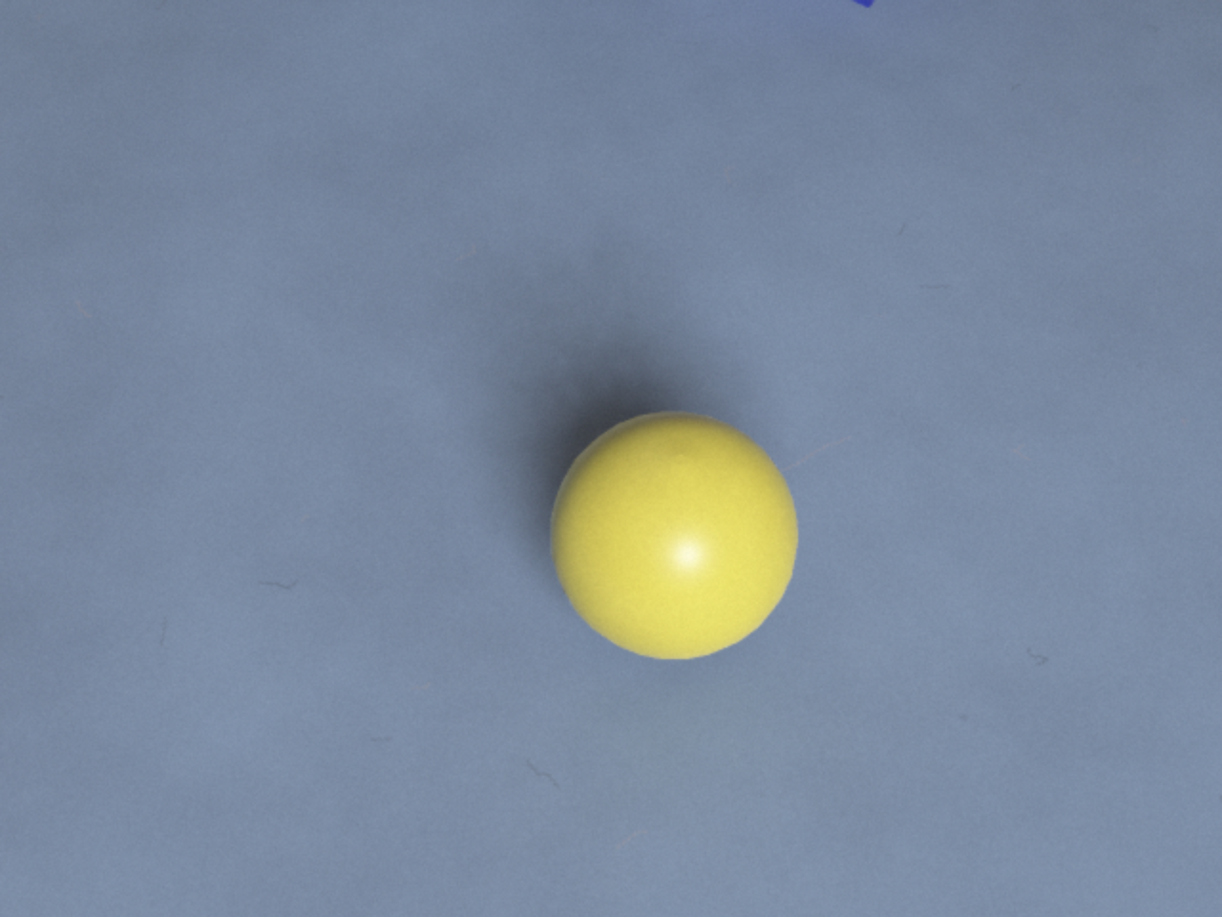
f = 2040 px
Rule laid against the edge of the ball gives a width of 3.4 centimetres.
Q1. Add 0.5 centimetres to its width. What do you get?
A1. 3.9 centimetres

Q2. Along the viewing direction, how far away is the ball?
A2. roughly 27.3 centimetres

